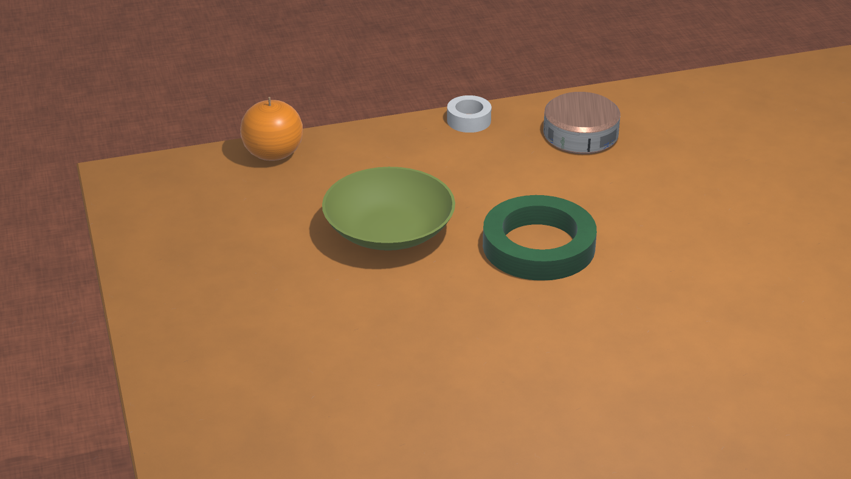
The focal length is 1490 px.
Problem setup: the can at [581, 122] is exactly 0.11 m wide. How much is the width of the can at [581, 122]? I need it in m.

0.11 m.

